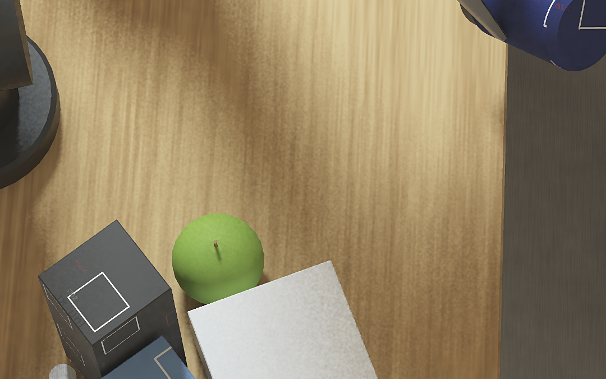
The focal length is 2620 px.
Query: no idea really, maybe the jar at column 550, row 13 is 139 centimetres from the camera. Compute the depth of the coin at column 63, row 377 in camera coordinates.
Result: 199 centimetres
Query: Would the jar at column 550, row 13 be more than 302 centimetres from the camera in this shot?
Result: Nope
